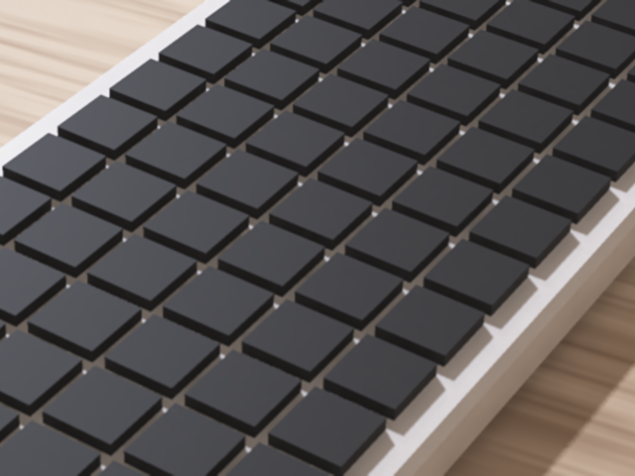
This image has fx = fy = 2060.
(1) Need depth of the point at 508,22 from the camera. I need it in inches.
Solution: 19.7
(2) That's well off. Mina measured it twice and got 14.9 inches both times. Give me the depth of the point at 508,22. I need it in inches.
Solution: 14.9
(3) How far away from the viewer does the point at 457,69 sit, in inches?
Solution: 14.4
